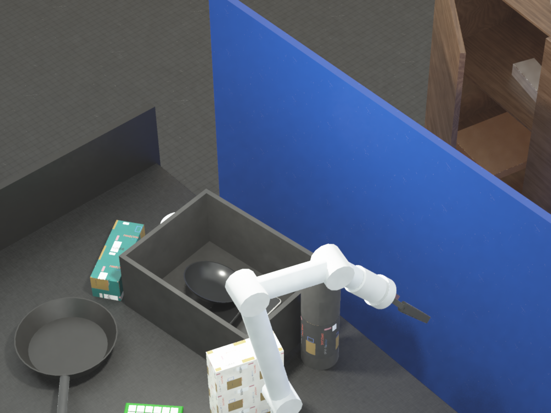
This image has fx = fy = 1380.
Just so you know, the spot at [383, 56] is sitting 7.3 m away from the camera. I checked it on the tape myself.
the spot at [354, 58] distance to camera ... 7.3 m
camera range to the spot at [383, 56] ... 7.3 m
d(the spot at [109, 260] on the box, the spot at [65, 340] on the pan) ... 0.3 m
